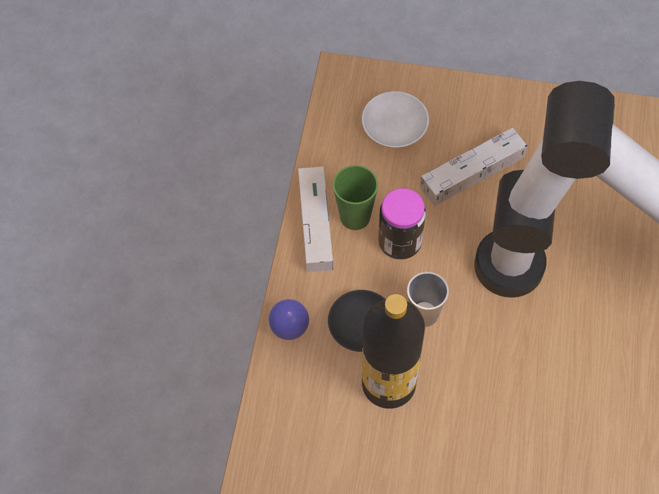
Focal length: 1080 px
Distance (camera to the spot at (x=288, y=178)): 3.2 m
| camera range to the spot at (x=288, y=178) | 3.2 m |
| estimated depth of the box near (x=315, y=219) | 2.06 m |
